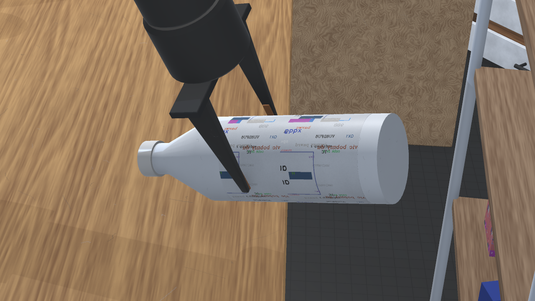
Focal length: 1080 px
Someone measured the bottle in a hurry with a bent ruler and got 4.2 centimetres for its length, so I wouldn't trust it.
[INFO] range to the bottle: 80.4 centimetres.
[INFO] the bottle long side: 22.4 centimetres.
